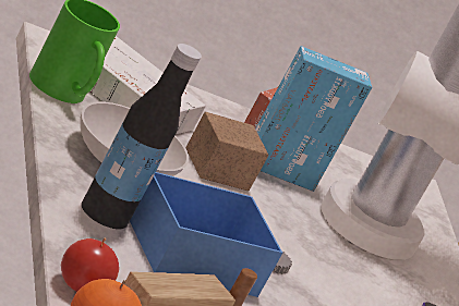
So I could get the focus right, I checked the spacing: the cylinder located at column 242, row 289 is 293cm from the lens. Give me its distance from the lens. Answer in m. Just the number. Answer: 2.93
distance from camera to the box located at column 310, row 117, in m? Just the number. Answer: 3.28
